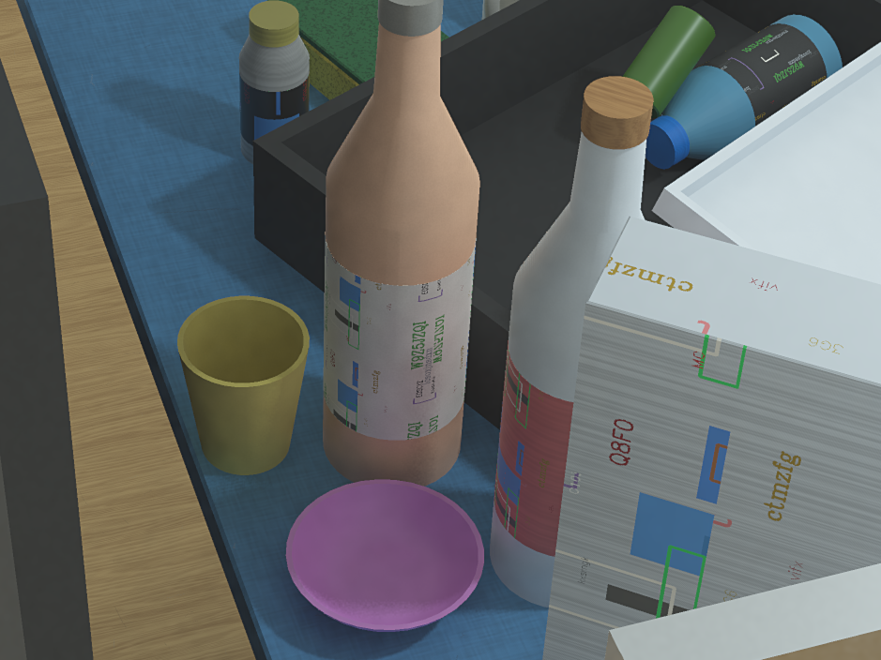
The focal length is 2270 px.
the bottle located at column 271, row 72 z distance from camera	136 centimetres
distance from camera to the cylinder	138 centimetres
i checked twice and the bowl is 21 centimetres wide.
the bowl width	21 centimetres
